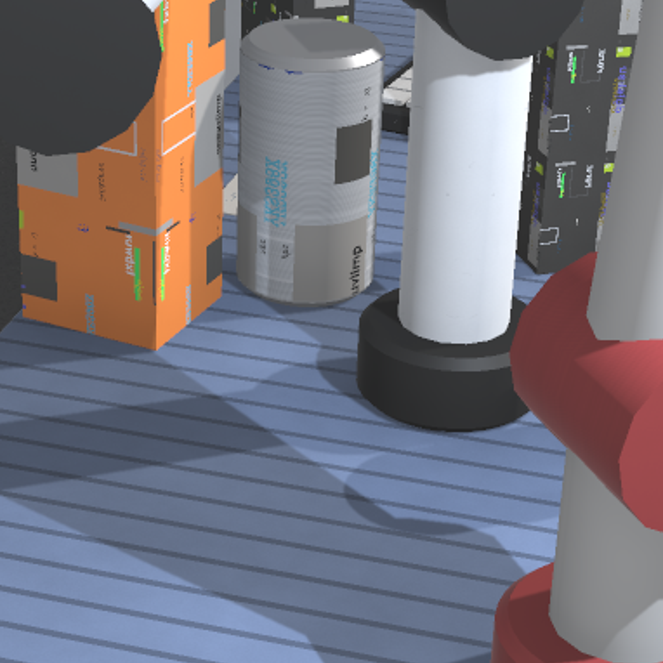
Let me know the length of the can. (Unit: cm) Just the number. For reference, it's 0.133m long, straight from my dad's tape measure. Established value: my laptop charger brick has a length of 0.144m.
13.3
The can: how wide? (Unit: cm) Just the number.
6.4
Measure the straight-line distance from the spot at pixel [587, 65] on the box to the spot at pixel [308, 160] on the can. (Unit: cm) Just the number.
14.3
